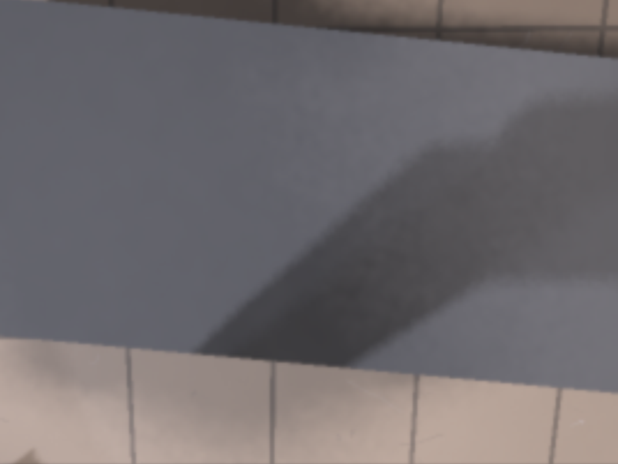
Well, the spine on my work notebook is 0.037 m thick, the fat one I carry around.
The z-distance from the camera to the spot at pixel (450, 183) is 0.102 m.
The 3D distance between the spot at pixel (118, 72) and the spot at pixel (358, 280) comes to 0.047 m.
